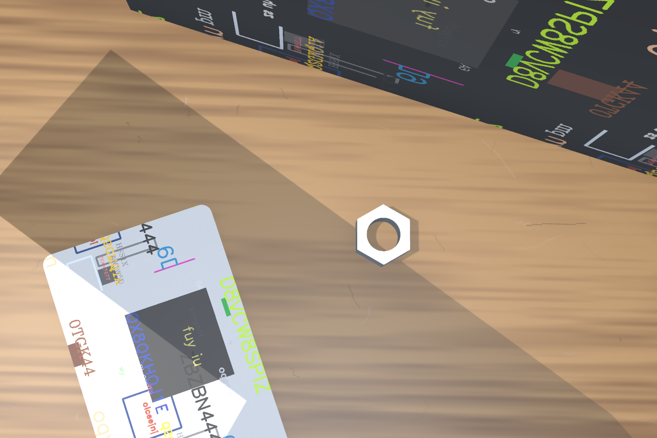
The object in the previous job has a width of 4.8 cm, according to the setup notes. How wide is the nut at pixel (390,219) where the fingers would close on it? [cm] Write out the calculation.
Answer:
Depth ≈ 30.5 cm
Edges: (355, 235), (409, 235)
Size in the image = 409 − 355 = 54 px
Focal length ≈ 1010 px
True size = depth × size in the image / focal length = 30.5 × 54 / 1010 = 1.6 cm
